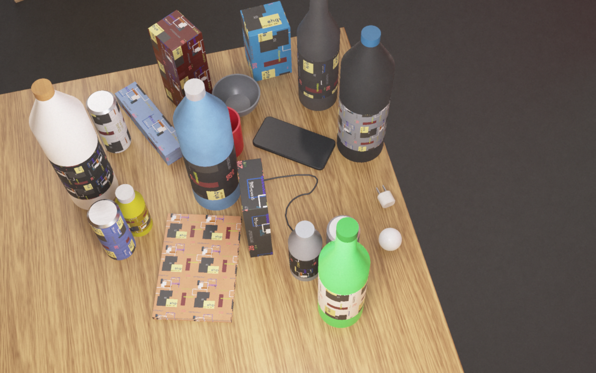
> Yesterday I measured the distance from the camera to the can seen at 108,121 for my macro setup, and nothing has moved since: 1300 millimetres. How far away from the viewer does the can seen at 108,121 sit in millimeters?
1300 millimetres
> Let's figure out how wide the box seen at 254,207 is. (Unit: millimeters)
about 38 millimetres
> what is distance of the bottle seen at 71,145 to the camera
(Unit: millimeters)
about 1158 millimetres
